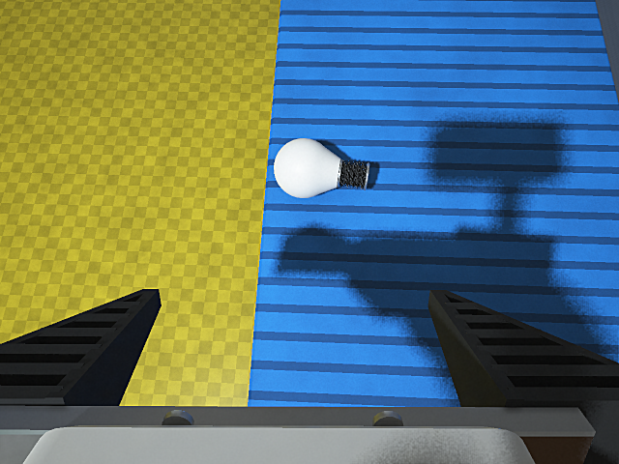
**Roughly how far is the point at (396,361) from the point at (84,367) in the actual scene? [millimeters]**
178

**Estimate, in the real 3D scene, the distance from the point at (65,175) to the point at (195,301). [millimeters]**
530

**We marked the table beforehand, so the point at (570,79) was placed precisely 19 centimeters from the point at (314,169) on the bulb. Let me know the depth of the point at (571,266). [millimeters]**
239

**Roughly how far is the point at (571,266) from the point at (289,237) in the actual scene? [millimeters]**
161

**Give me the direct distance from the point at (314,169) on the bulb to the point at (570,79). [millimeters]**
190

